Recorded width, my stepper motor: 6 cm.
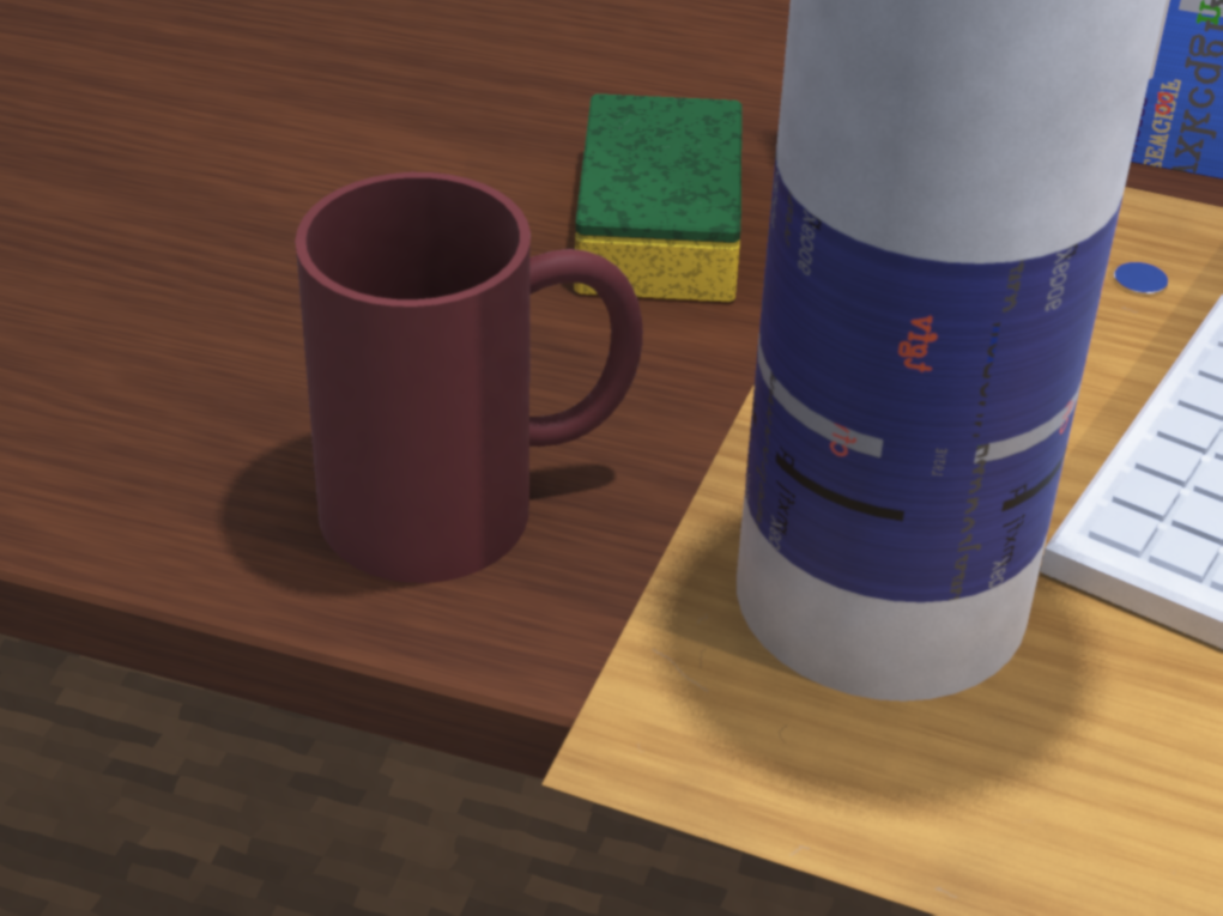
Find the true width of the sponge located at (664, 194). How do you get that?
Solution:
Distance ~ 73.0 cm
Edge pixels: (578, 194), (741, 201)
Size in the image = sqrt((741 - 578)**2 + (201 - 194)**2) = 163 px
Focal length ~ 2030 px
Physical size = distance * size in the image / focal length = 73.0 * 163 / 2030 = 5.9 cm
